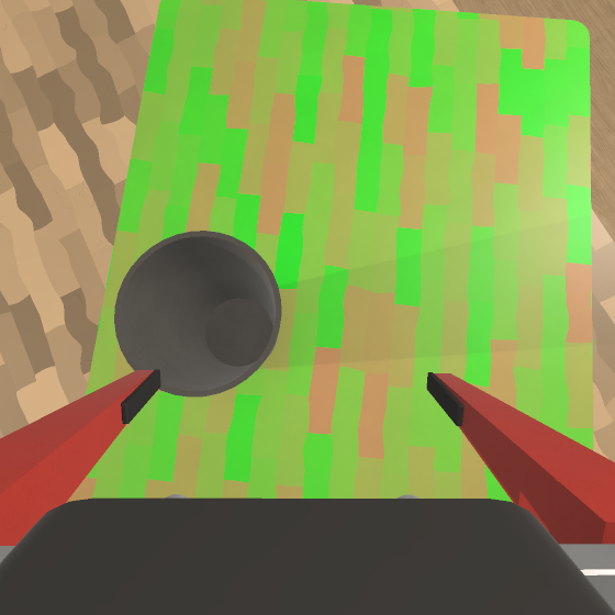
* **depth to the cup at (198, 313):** 28 cm
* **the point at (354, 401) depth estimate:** 29.1 cm
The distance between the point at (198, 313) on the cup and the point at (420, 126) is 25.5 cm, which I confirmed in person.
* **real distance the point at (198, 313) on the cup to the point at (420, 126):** 25.5 cm
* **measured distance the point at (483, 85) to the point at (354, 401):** 30.8 cm
